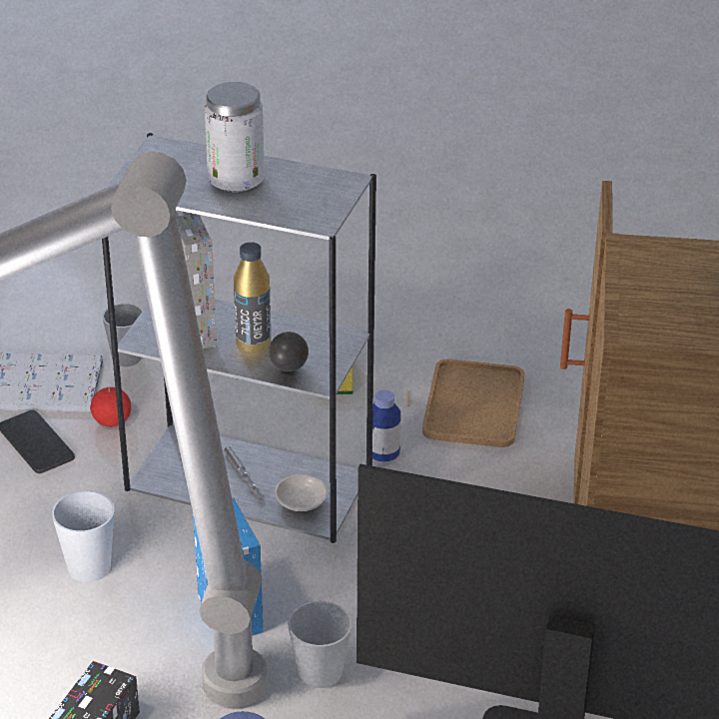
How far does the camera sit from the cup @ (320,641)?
~8.5 feet.
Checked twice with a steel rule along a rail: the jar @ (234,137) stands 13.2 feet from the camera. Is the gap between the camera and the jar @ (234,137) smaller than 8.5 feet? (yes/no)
No.
